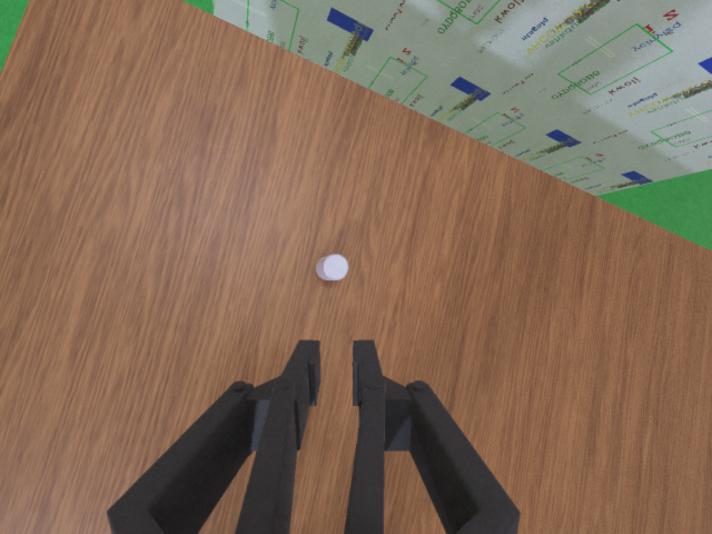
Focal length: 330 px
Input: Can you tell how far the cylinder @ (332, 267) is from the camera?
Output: 256 mm
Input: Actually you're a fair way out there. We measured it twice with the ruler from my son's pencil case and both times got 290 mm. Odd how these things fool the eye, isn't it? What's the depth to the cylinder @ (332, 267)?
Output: 290 mm
